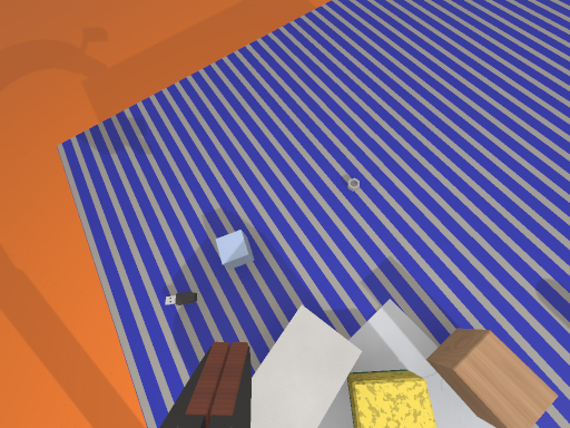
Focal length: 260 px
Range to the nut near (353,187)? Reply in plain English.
The z-distance from the camera to the nut near (353,187) is 30.8 cm.

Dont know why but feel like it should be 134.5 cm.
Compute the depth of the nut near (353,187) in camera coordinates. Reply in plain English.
The depth at the nut near (353,187) is 30.8 cm.

